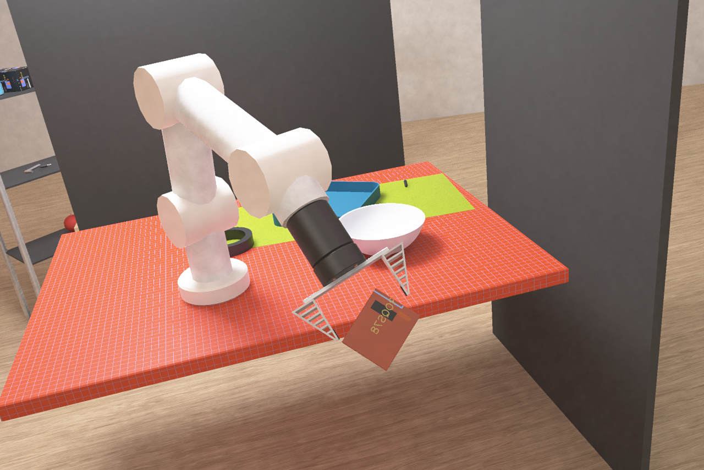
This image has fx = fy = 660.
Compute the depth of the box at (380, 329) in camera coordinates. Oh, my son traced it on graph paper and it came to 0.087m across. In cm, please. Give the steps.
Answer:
Physical size ≈ 8.7 cm (as stated)
Opposite edges: (358, 315), (403, 343)
Size in pixels = √((403 − 358)² + (343 − 315)²) = 53 px
Distance from the camera = focal length × physical size / size in pixels = 660 × 8.7 / 53 = 108.3 cm
